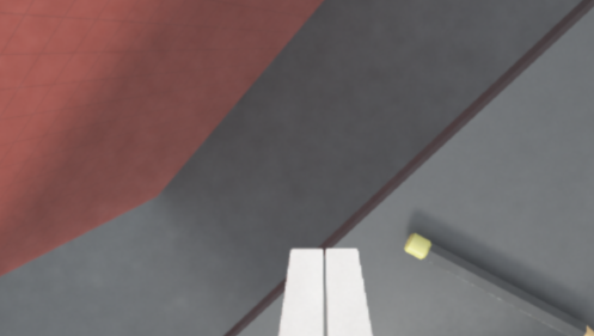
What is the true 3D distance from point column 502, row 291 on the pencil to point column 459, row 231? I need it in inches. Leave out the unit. 1.2
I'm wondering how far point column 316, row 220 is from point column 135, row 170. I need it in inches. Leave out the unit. 17.3
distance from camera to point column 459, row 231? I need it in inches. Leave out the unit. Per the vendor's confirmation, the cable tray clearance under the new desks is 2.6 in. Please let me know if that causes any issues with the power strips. 8.7
